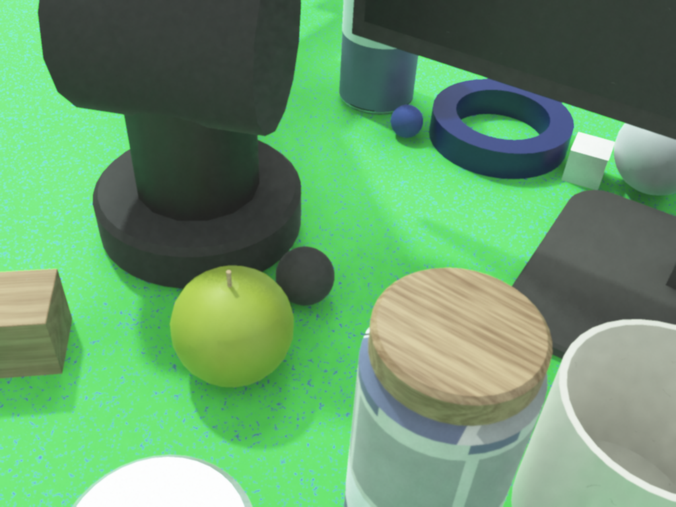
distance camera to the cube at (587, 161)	541 mm
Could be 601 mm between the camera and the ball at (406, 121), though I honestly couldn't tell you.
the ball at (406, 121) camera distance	576 mm
